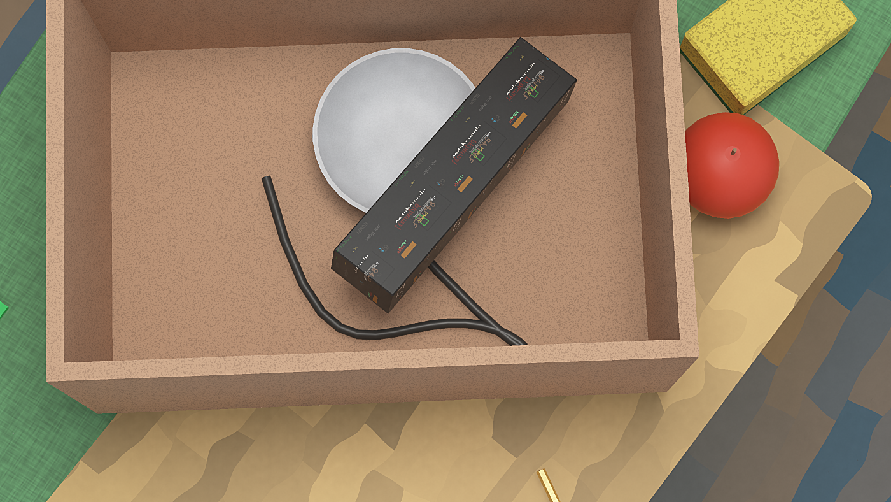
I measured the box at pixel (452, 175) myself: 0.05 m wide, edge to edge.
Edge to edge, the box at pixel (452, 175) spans 0.05 m.
